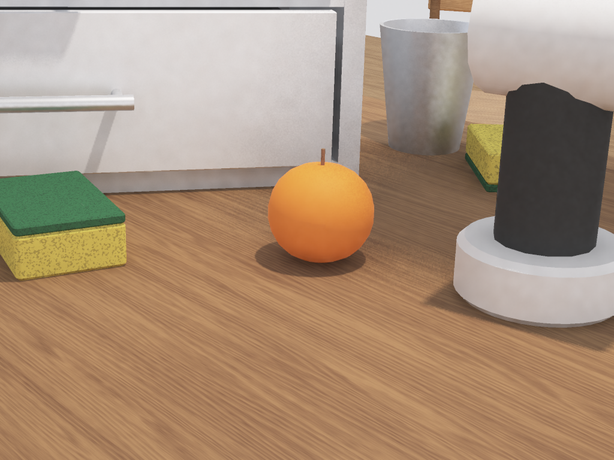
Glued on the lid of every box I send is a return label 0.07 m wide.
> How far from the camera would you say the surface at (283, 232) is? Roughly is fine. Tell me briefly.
Roughly 0.62 m.
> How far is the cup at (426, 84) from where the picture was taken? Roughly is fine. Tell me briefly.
I'd say 0.87 m.
